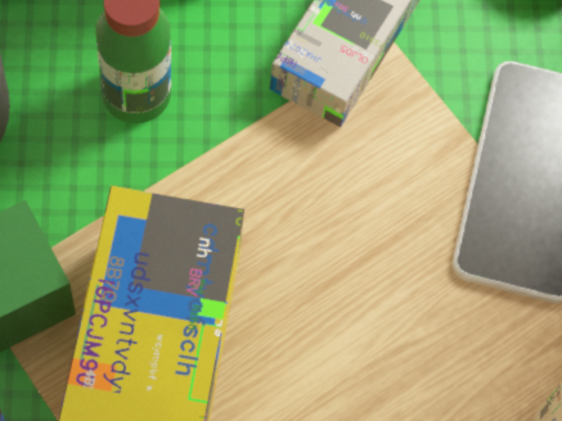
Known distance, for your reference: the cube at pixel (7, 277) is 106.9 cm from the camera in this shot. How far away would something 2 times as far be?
213.8 cm
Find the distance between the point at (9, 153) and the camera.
118.2 cm
